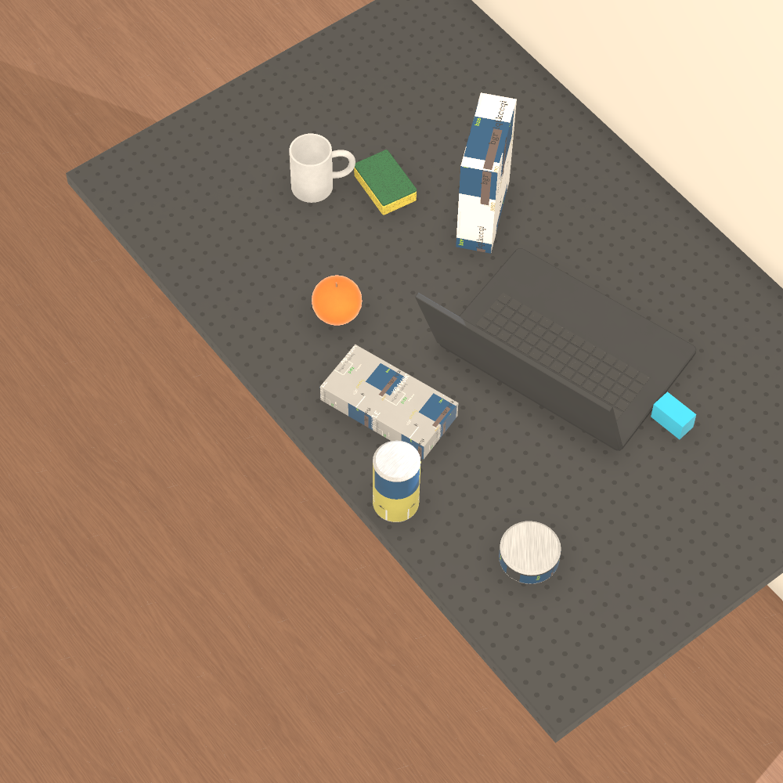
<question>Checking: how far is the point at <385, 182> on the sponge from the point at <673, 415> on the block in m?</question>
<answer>0.6 m.</answer>
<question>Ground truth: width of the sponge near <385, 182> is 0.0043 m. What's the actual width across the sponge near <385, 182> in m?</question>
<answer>It looks closer to 0.07 m, so I'd double-check that 0.0043 m.</answer>
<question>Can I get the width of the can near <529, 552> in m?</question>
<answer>0.08 m.</answer>
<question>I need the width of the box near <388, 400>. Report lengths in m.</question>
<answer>0.1 m.</answer>
